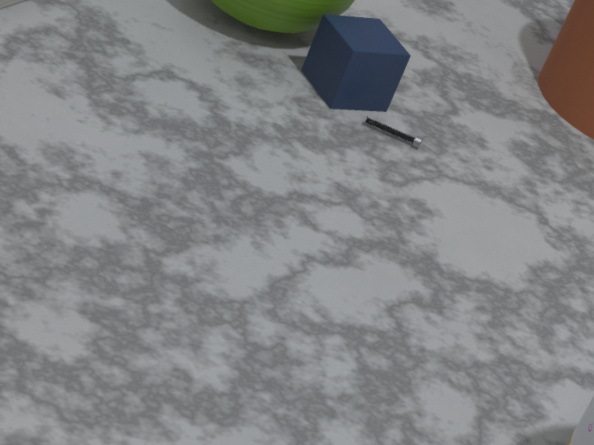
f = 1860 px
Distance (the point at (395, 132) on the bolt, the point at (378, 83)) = 0.021 m
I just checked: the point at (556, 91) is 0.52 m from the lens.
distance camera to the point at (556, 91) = 0.52 m
